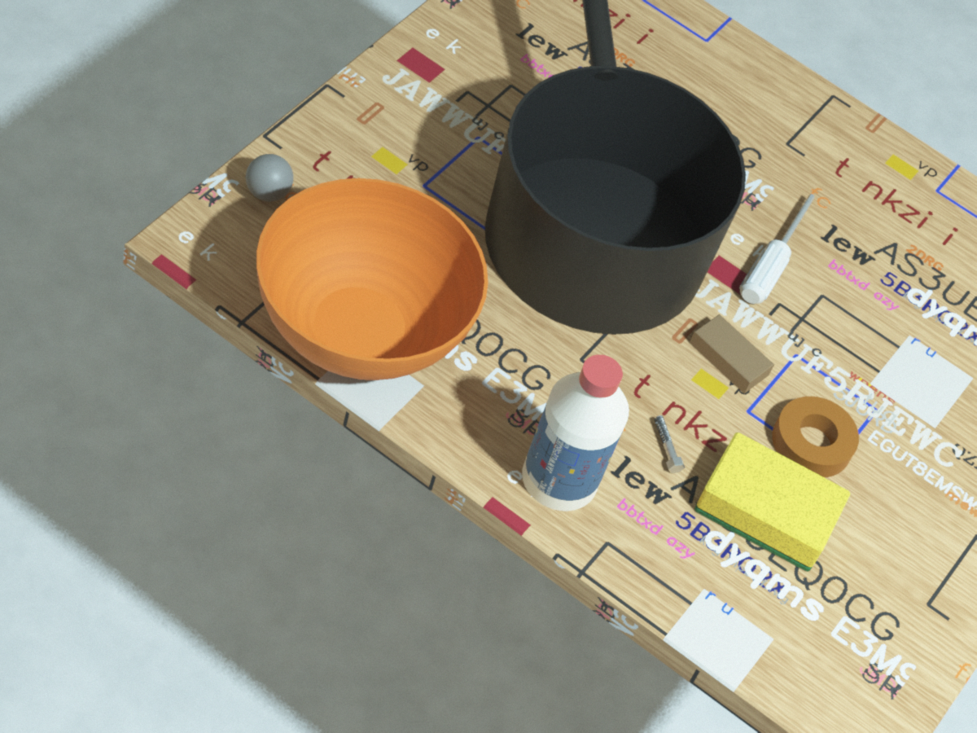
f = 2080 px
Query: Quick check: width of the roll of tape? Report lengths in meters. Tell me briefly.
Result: It's about 0.07 m across.
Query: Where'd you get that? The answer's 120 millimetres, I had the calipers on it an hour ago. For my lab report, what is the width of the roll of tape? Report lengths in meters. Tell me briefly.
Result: 0.12 m, as you mentioned.
